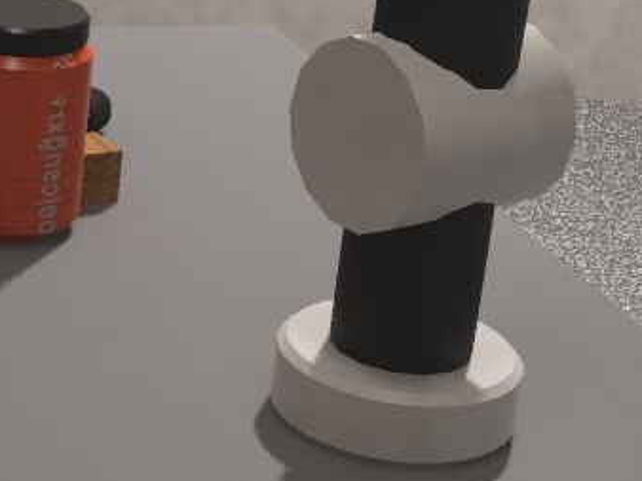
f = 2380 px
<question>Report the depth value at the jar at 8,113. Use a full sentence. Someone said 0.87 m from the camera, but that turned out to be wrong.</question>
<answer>Measured from the camera, the jar at 8,113 is 1.189 m away.</answer>
